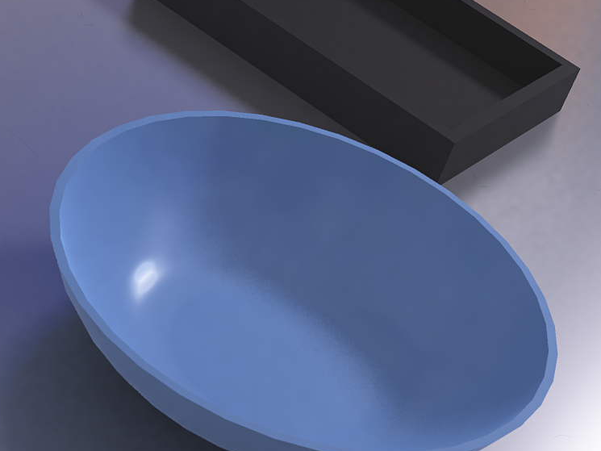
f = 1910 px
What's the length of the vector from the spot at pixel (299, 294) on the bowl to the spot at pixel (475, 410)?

Roughly 7.8 cm.

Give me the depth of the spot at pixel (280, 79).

Roughly 74 cm.

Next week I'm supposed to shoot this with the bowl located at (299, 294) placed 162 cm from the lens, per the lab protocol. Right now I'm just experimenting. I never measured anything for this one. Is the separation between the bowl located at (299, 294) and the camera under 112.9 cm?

Yes.

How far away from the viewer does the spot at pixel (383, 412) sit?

59.5 cm, roughly.

